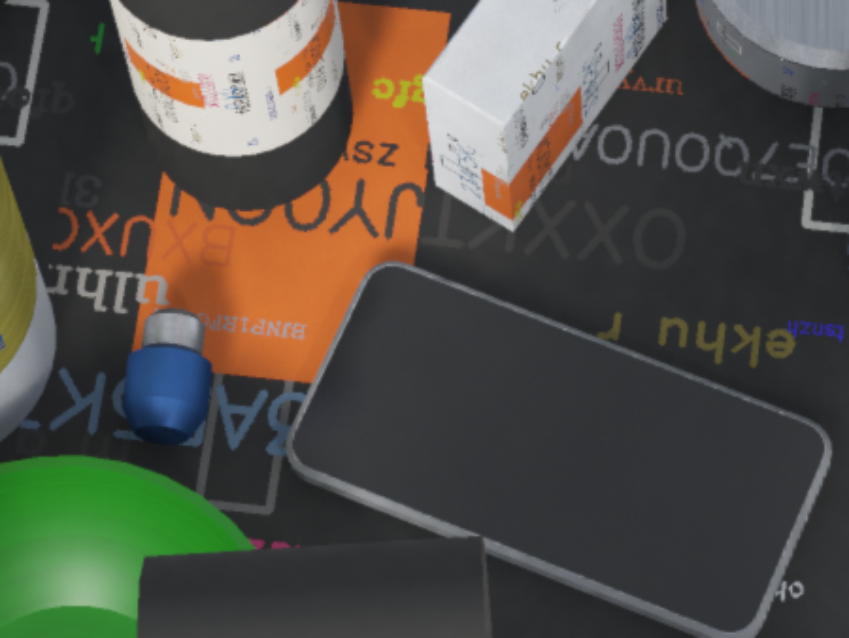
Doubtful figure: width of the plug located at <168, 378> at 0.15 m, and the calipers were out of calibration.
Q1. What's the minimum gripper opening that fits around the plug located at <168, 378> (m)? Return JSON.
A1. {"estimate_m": 0.02}

